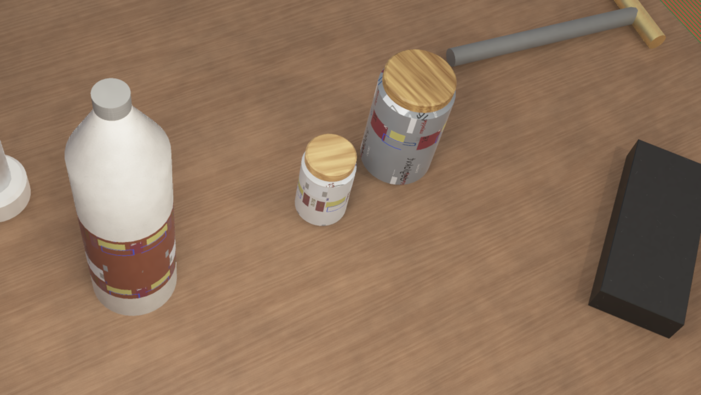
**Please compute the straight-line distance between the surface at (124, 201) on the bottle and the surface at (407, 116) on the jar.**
Roughly 34 cm

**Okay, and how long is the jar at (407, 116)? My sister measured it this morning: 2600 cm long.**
2600 cm can't be right. It looks like about 17 cm.

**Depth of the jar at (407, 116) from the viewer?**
Roughly 94 cm

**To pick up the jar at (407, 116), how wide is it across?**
Roughly 8 cm

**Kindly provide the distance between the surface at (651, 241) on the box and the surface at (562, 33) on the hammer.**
Roughly 34 cm

